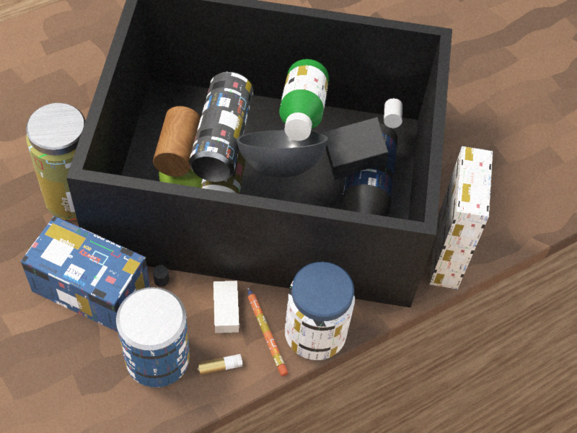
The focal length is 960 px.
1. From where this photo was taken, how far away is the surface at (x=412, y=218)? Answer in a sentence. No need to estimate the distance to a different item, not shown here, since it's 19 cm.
Relative to the camera, the surface at (x=412, y=218) sits at a depth of 116 cm.
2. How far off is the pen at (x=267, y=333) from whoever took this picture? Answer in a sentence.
The pen at (x=267, y=333) sits 112 cm from the camera.
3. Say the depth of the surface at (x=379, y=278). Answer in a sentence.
Along the camera's viewing axis, the surface at (x=379, y=278) is 111 cm out.
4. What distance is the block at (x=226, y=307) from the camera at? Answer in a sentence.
Measured from the camera, the block at (x=226, y=307) is 112 cm away.
